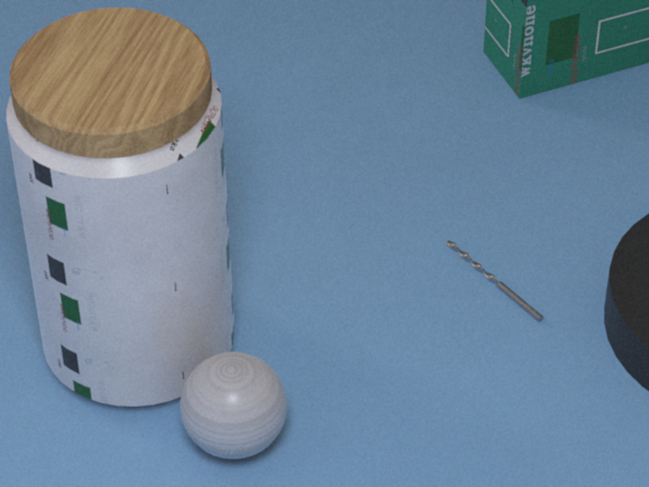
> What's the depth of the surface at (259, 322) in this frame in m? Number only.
0.817
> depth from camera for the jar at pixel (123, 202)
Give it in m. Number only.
0.696
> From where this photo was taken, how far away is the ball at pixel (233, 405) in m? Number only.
0.734
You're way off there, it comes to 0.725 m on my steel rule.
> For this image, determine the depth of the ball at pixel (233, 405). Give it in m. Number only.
0.725
